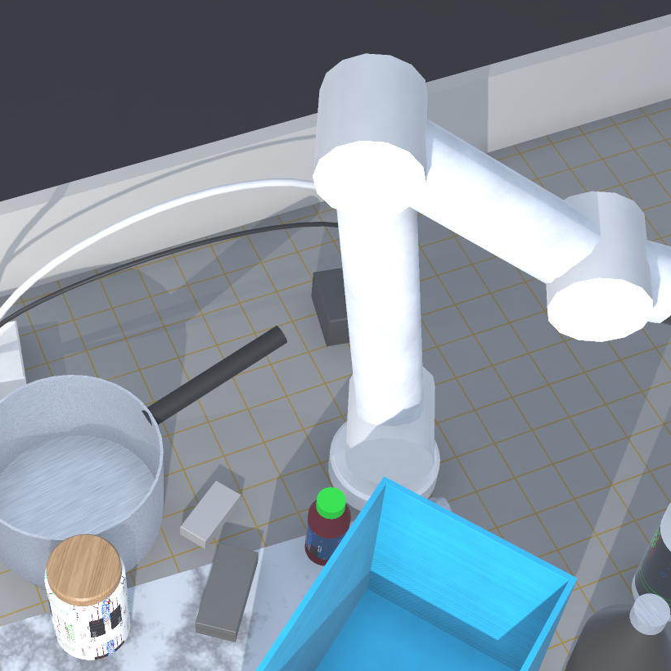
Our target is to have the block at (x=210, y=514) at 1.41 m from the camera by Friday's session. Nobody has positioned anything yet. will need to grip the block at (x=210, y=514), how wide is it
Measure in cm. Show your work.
Distance ~ 160.4 cm
Endpoints: (197, 504), (223, 524)
Size in the image = sqrt((223 - 197)**2 + (524 - 504)**2) = 33 px
Focal length ~ 1490 px
Actual size = distance * size in the image / focal length = 160.4 * 33 / 1490 = 3.6 cm
